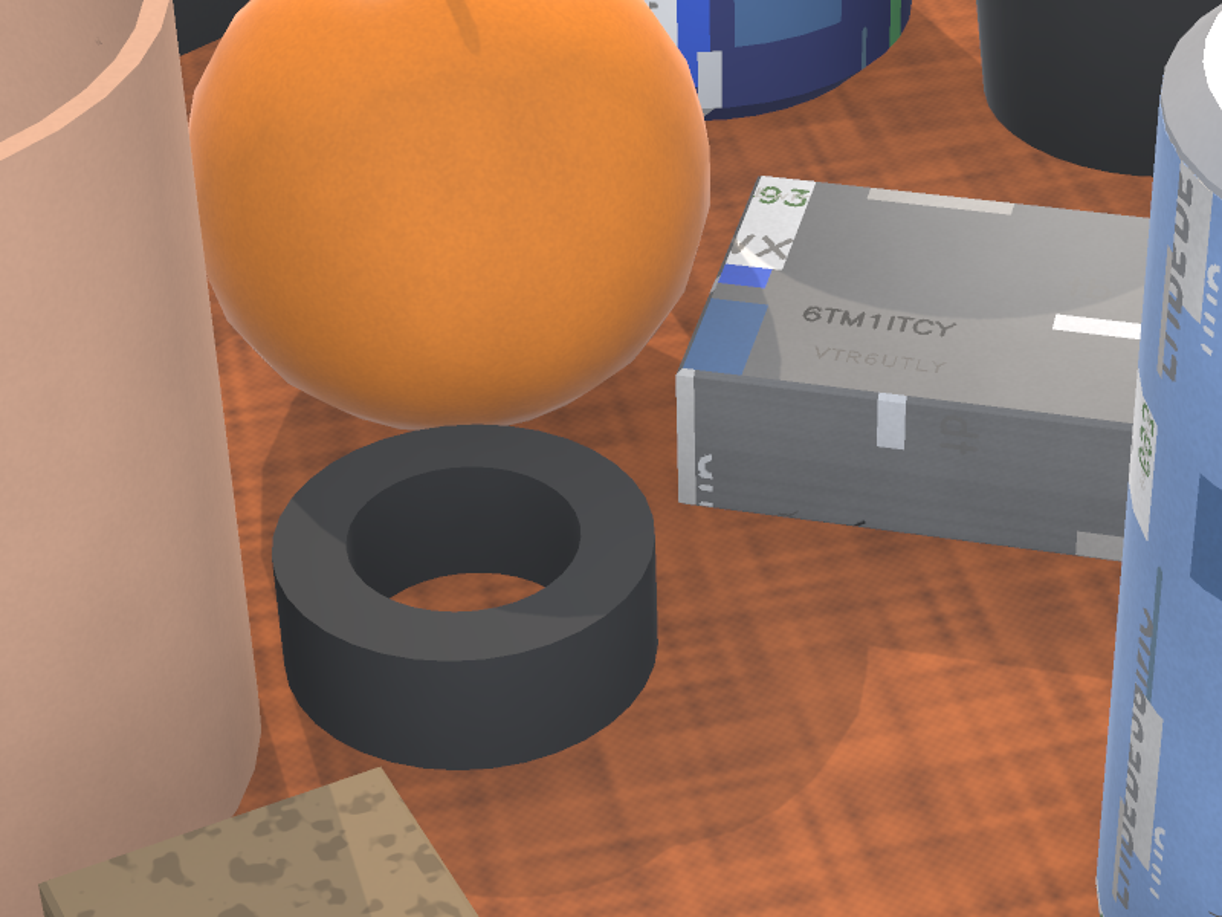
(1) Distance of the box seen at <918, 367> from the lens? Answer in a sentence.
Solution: I'd estimate 0.465 meters.
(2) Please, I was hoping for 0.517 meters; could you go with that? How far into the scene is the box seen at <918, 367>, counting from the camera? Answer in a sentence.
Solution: The camera is 0.465 meters from the box seen at <918, 367>.
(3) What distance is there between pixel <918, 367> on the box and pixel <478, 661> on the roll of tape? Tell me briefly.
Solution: About 0.083 meters, straight-line.
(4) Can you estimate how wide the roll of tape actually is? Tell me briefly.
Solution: Probably around 0.051 meters.
